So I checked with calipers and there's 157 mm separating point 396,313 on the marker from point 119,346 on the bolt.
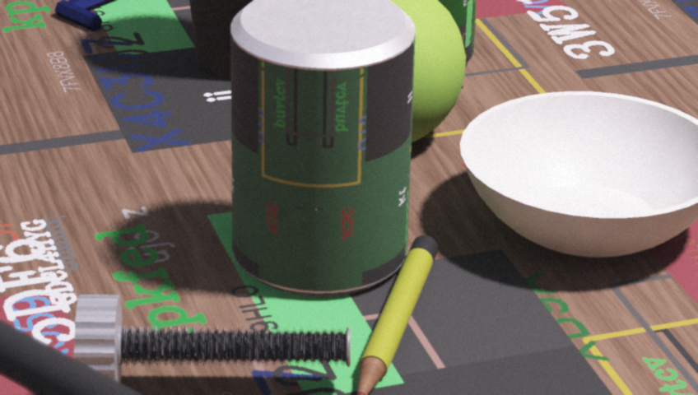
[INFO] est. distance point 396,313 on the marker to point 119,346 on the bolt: 157 mm
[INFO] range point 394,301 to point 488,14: 426 mm
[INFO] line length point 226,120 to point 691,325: 359 mm
